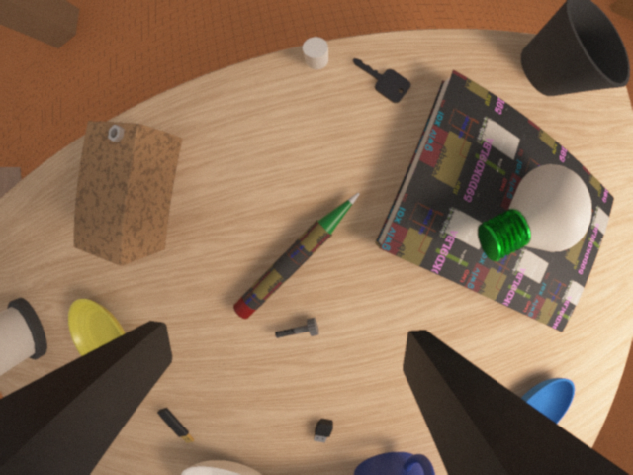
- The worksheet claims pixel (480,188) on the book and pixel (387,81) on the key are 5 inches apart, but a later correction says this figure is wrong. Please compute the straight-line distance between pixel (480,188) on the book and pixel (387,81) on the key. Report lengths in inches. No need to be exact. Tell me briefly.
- Somewhere around 4 inches.
